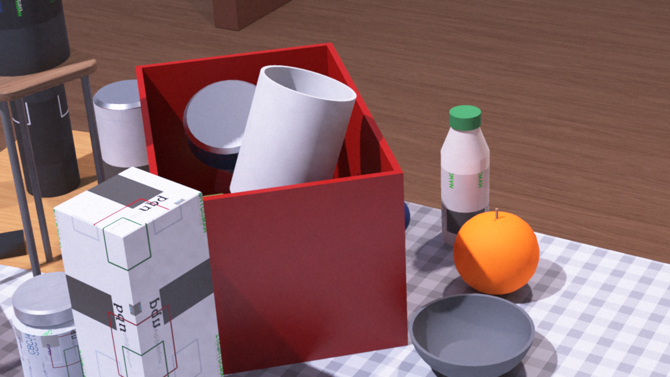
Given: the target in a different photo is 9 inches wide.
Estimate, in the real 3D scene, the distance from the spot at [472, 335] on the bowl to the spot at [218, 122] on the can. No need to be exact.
Approximately 12 inches.

